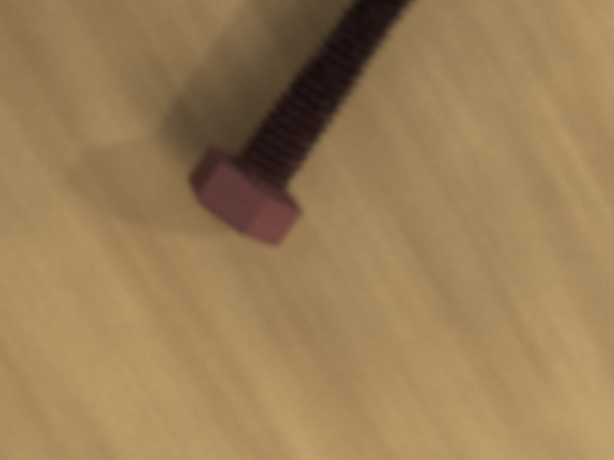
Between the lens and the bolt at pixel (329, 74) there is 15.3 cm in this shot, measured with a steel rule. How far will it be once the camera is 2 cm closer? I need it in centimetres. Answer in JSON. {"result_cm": 13.3}
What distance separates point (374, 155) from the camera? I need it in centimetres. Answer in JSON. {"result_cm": 16.1}
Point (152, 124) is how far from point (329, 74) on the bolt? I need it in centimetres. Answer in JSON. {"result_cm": 2.7}
